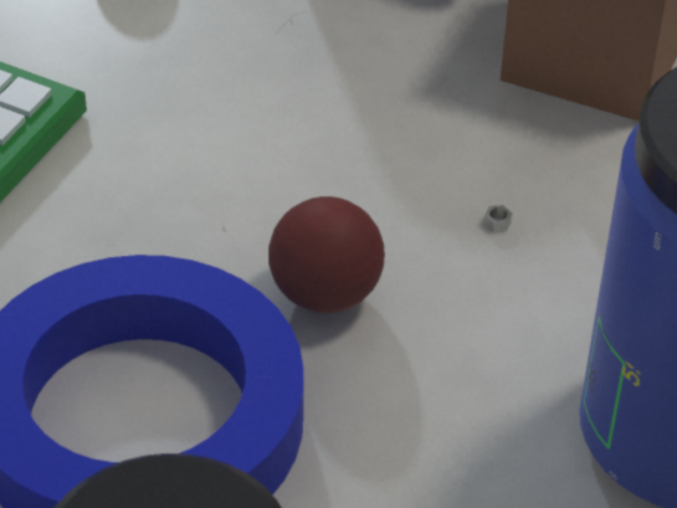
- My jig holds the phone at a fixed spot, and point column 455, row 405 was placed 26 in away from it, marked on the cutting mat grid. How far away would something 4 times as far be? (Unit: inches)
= 104
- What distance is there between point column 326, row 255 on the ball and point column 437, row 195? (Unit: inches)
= 3.6
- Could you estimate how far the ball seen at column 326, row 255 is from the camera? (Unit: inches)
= 26
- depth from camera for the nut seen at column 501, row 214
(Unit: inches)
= 28.6
